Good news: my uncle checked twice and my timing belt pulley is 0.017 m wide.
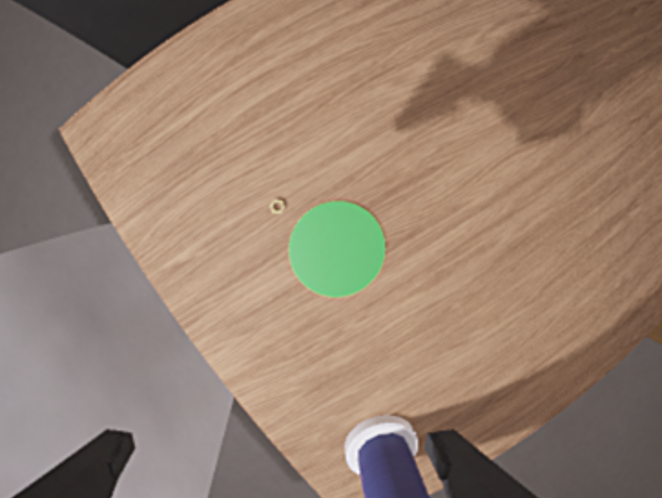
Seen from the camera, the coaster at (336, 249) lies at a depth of 0.38 m.
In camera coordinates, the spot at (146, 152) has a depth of 0.34 m.
